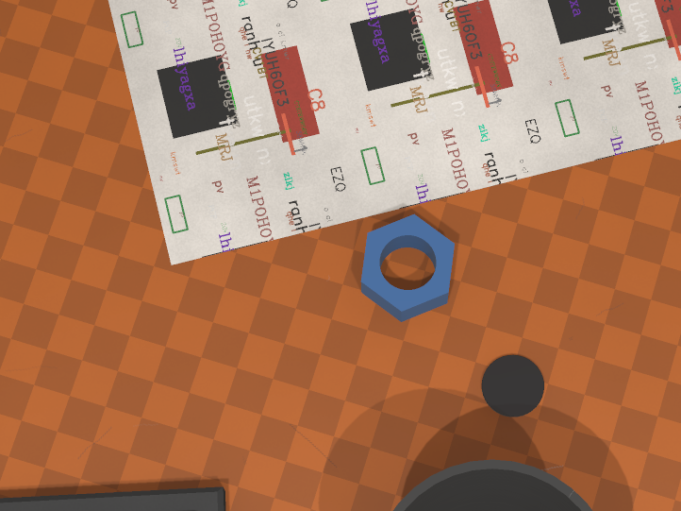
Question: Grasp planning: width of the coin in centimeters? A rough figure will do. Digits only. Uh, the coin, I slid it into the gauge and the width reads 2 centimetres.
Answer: 2

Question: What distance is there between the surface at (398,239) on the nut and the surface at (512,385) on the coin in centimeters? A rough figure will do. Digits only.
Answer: 6

